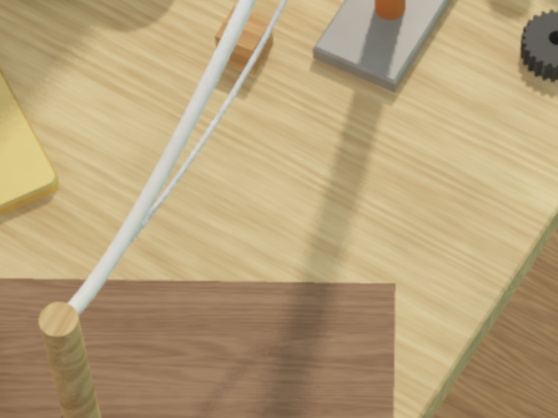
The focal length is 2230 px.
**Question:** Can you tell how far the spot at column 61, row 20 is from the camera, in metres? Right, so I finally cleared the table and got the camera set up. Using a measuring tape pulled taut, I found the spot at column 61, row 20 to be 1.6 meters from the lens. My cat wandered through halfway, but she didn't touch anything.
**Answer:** 1.6 meters

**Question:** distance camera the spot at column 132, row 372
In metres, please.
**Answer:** ~1.4 meters

